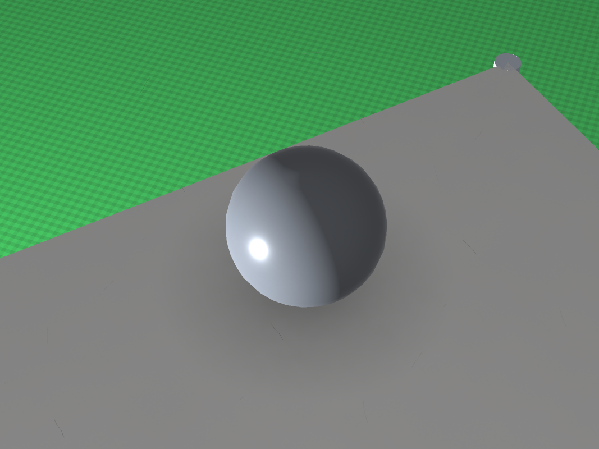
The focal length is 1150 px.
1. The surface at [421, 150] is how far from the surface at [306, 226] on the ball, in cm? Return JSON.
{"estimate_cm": 12.9}
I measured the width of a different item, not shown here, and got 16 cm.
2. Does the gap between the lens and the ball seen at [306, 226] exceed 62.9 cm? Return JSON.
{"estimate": false}
